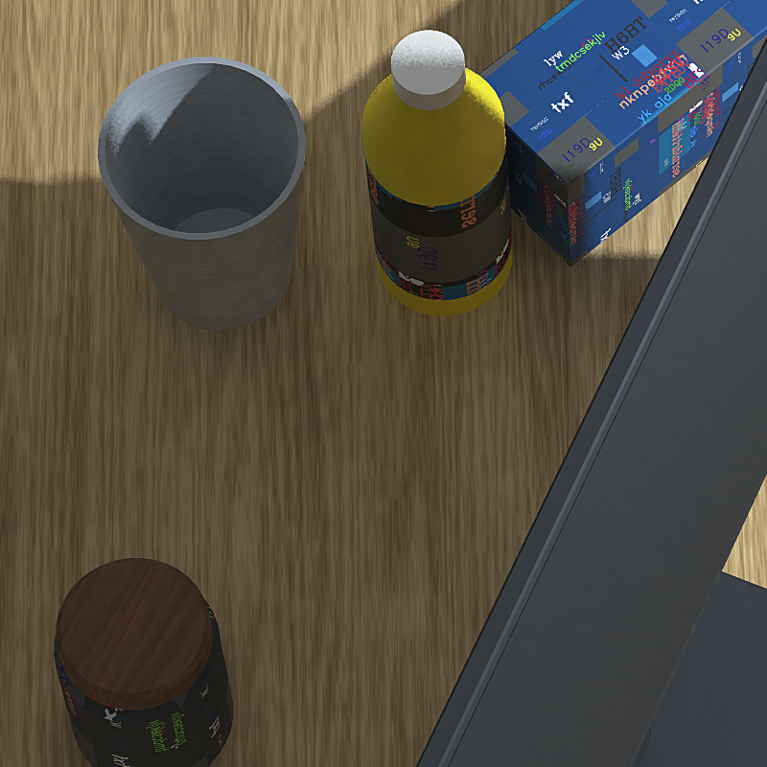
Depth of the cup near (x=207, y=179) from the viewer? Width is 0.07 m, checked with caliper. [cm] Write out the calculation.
True size ≈ 7.0 cm (from the question)
Endpoints: (128, 232), (305, 146)
Size in pixels = √((305 − 128)² + (232 − 146)²) = 197 px
Focal length ≈ 5400 px
Depth = focal length × true size ÷ size in pixels = 5400 × 7.0 ÷ 197 = 191.9 cm
